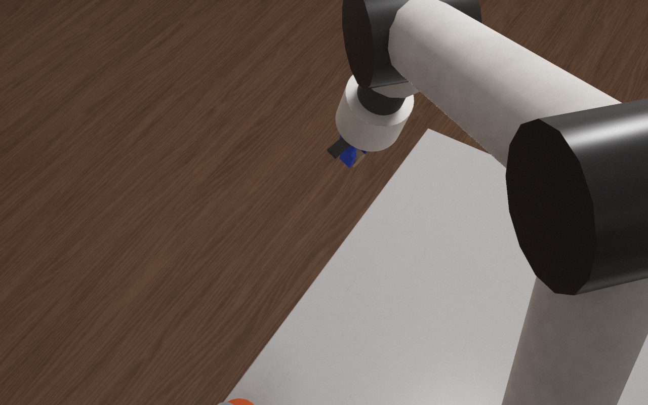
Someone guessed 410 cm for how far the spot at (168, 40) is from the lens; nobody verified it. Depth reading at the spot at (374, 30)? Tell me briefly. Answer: Looks like 83.1 cm.
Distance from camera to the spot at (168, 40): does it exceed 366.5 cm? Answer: no
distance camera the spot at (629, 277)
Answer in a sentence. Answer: That's 49.3 cm.
